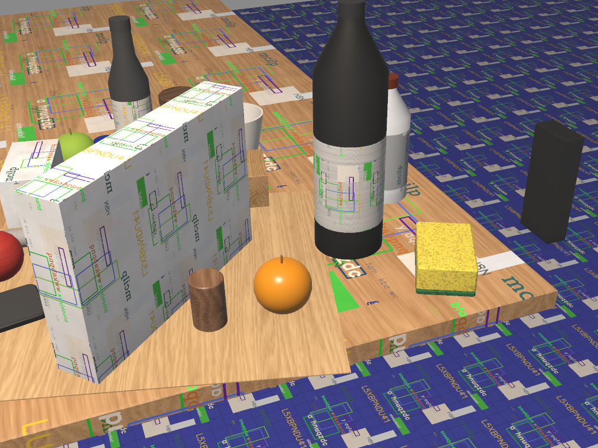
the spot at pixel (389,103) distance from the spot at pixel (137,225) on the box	0.41 meters.
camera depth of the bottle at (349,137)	0.852 meters.
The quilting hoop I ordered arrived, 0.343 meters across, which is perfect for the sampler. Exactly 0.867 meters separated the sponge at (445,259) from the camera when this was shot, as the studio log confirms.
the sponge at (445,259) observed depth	0.867 meters.
